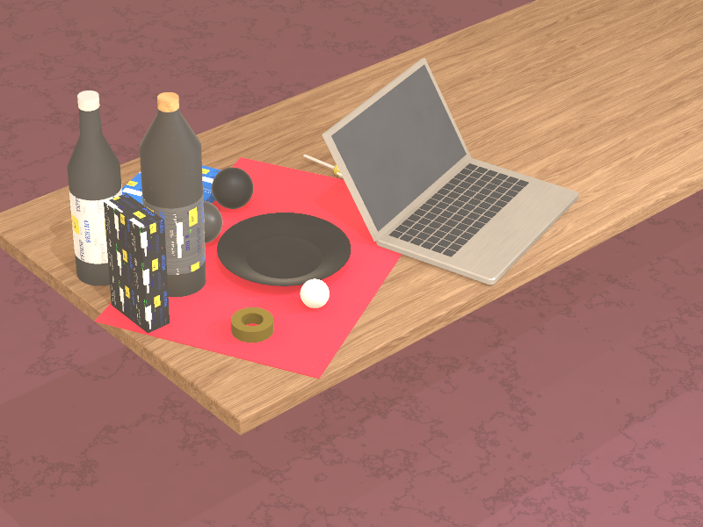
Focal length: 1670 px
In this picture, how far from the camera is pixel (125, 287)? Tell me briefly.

The camera is 2.39 metres from pixel (125, 287).

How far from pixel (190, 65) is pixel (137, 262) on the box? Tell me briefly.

Roughly 2.33 metres in a straight line.

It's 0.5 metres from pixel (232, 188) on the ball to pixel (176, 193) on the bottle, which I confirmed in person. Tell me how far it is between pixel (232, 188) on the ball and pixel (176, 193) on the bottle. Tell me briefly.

0.5 metres

